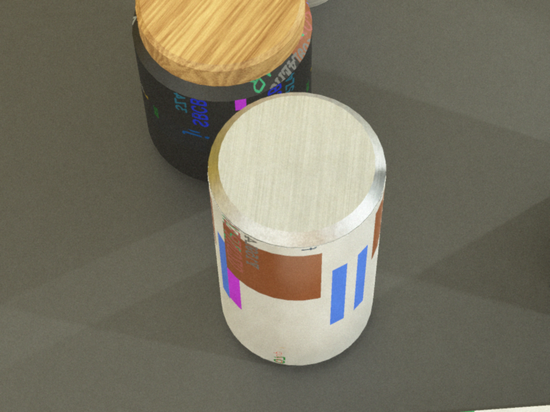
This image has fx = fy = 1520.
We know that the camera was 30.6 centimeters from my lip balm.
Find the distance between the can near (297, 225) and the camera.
It's about 54.6 centimeters away.
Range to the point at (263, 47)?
61.3 centimeters from the camera.
